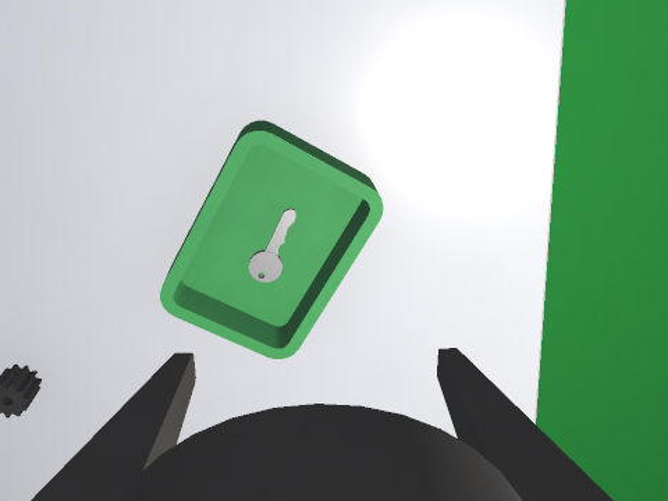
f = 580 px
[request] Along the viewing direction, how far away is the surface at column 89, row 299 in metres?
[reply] Approximately 0.351 m
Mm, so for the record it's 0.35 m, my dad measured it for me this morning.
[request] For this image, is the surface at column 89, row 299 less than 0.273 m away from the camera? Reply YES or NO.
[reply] NO
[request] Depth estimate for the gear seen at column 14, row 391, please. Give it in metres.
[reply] Approximately 0.345 m
